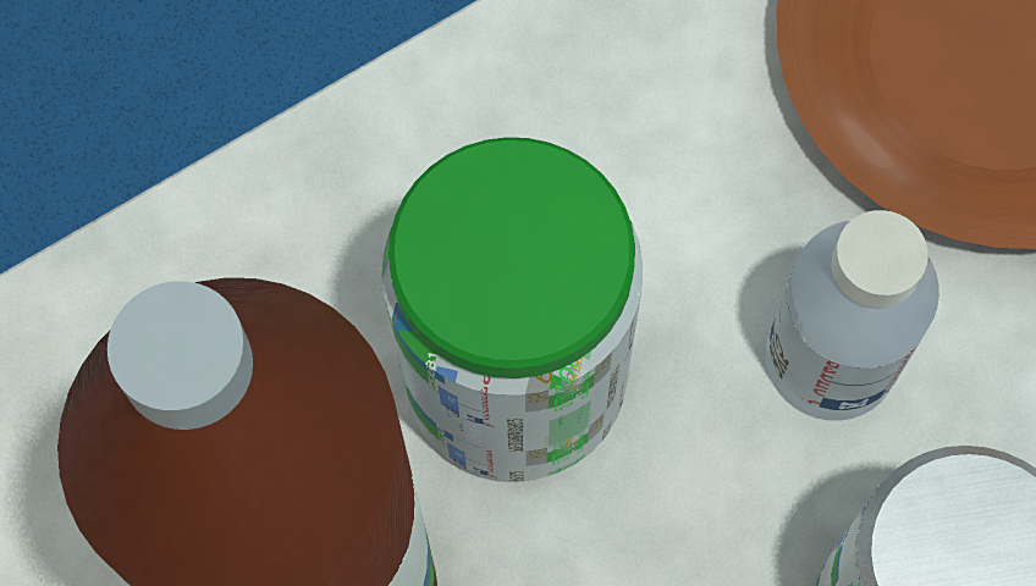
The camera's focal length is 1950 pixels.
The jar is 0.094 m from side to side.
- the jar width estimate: 0.094 m
